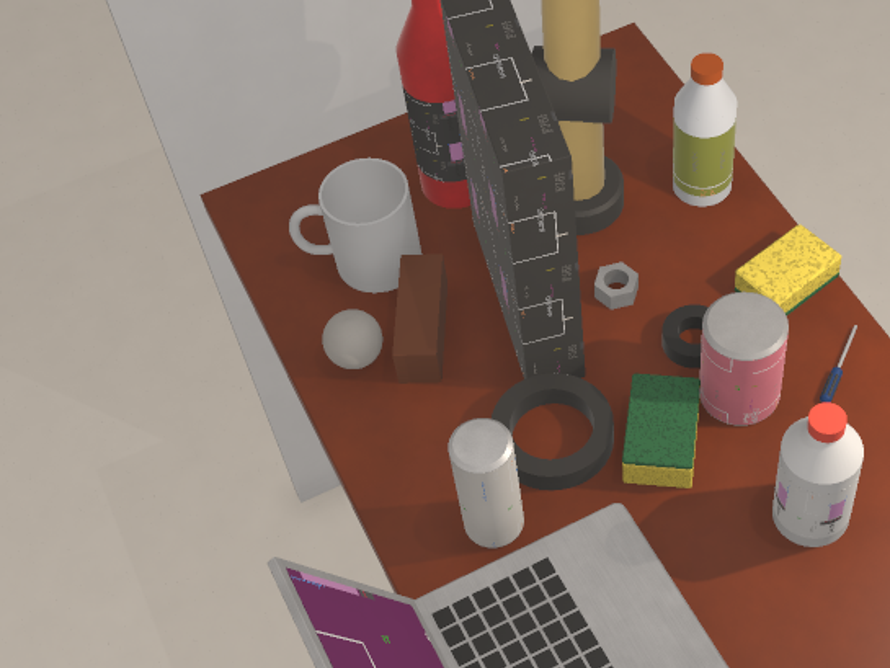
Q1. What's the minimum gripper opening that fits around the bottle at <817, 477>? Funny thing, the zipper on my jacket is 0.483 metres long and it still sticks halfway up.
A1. 0.064 metres

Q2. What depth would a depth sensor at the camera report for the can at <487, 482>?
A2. 1.205 metres

